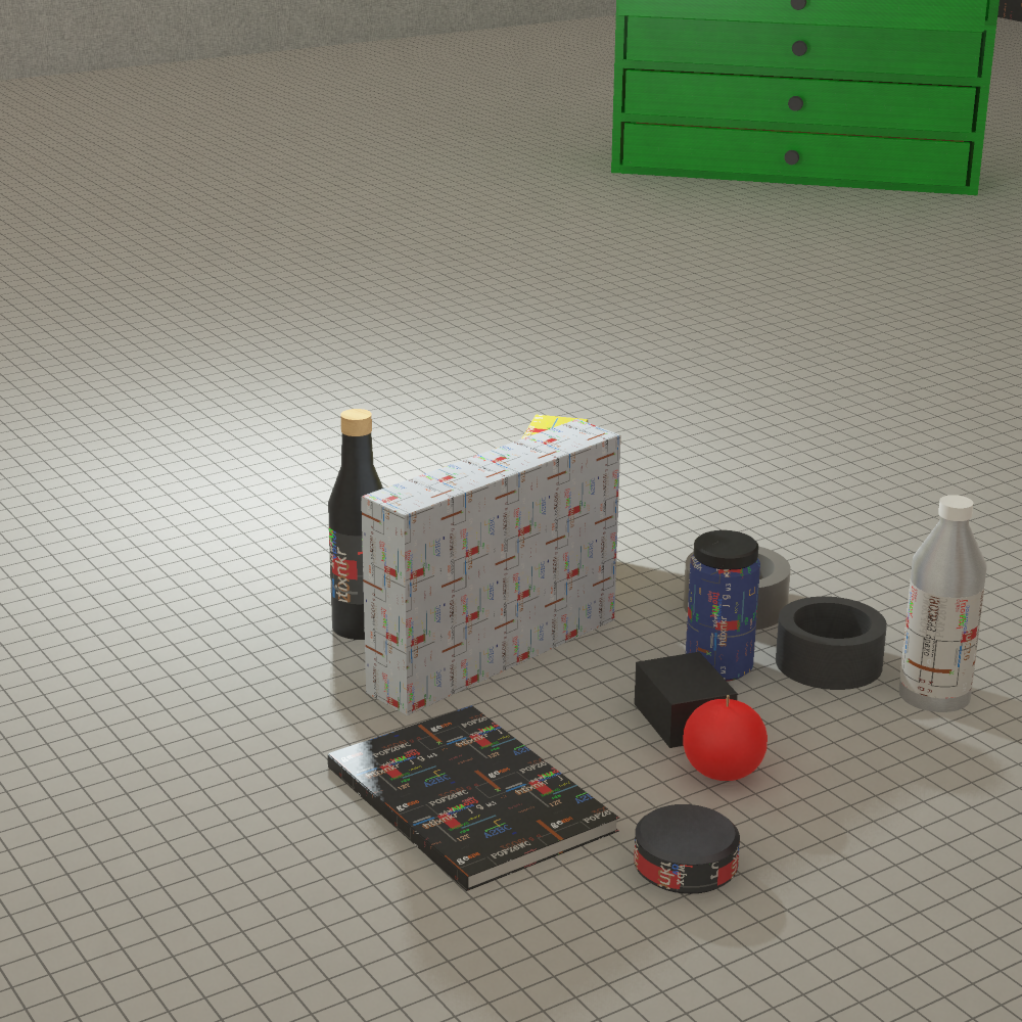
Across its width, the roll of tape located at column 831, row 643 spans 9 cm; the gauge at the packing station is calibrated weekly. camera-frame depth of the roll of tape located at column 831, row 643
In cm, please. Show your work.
Actual span ≈ 9.0 cm (as stated)
Opposite edges: (777, 639), (885, 647)
Span in pixels = sqrt((885 - 777)^2 + (647 - 639)^2) = 108 px
Focal length ≈ 1910 px
Depth = focal length * actual span / span in pixels = 1910 * 9.0 / 108 = 159.2 cm
